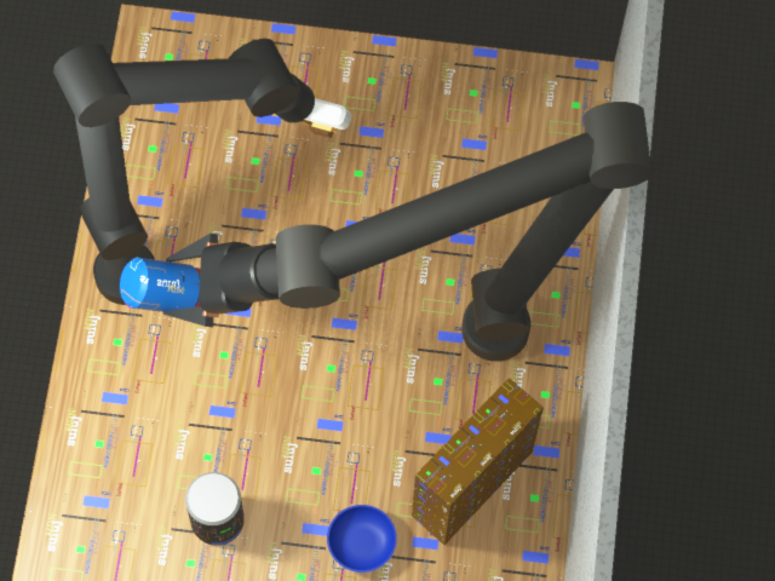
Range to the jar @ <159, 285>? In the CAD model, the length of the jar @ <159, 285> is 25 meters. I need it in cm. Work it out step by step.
25 meters can't be right, so I'll go by the picture.
True size ≈ 10.3 cm
Edge pixels: (120, 281), (198, 290)
Size in pixels = √((198 − 120)² + (290 − 281)²) = 79 px
Focal length ≈ 2280 px
Distance = focal length × true size / size in pixels = 2280 × 10.3 / 79 = 297.3 cm
